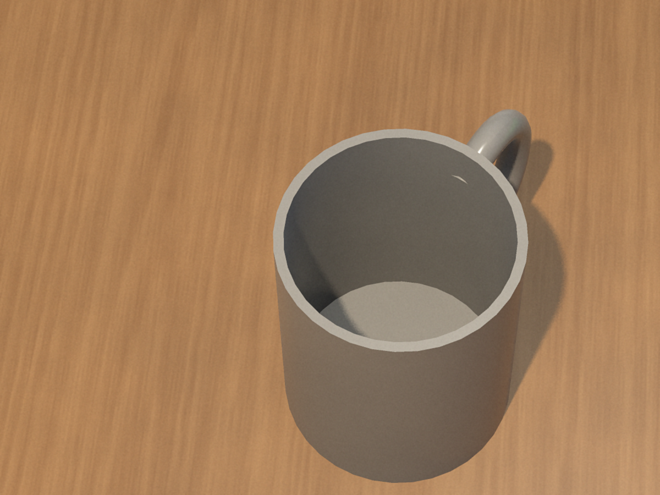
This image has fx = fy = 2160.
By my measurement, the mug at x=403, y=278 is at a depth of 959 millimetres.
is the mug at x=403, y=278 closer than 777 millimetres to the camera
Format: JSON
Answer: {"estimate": false}
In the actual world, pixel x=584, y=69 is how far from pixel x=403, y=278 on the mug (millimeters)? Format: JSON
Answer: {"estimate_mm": 145}
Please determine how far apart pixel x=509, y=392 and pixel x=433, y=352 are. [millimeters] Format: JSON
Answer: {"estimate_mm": 123}
